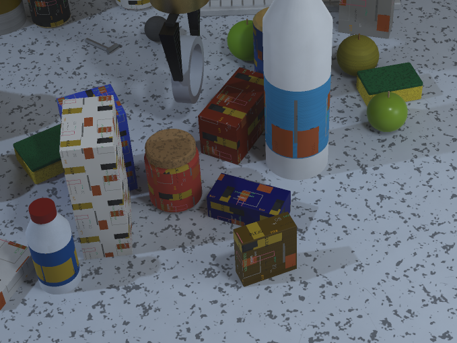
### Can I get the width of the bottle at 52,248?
About 5 cm.

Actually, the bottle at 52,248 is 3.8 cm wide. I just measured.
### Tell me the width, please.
3.8 cm.

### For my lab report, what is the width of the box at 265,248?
About 6 cm.

